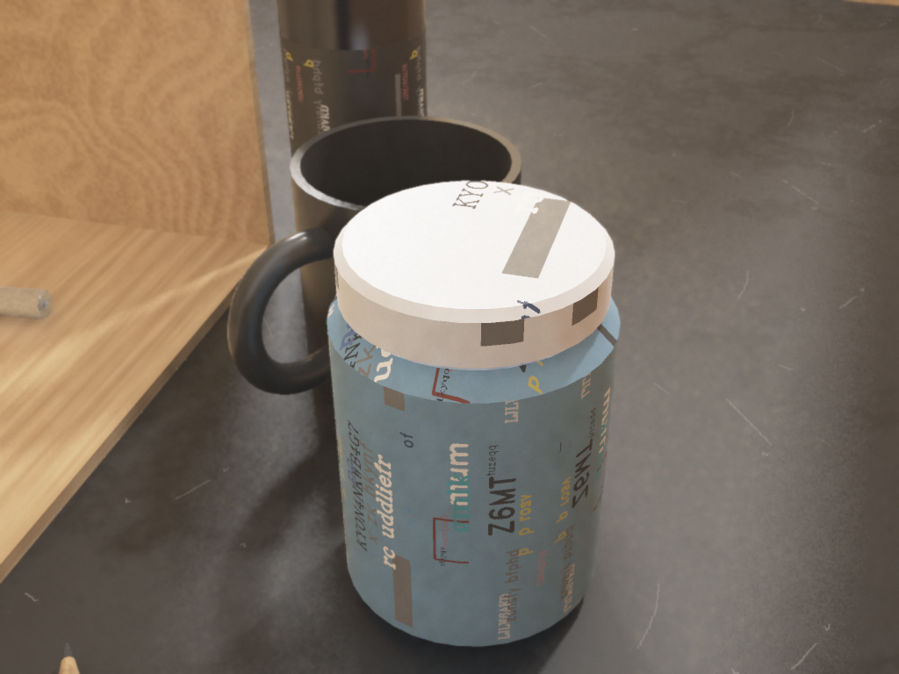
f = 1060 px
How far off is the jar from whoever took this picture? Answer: The camera is 21.9 cm from the jar.
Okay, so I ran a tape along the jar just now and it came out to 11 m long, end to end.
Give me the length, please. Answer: It looks closer to 11.3 cm, so I'd double-check that 11 m.
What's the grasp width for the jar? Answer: Roughly 6.3 cm.
